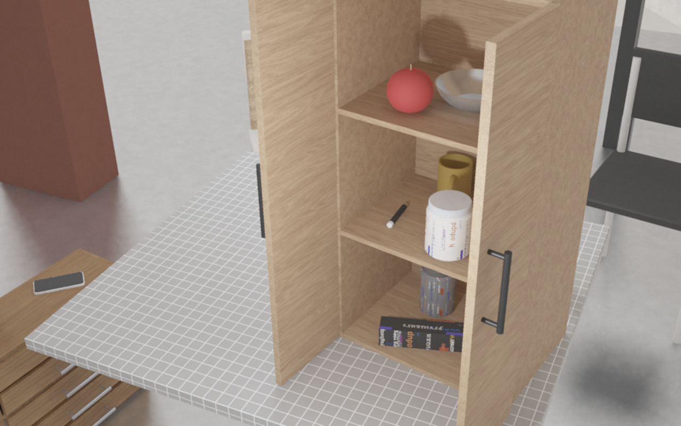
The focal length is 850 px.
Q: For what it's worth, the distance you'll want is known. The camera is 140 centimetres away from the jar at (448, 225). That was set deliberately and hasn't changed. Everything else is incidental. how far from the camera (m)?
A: 1.4
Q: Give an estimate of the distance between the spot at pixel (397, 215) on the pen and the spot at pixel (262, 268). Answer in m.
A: 0.43
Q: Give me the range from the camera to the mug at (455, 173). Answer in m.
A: 1.56
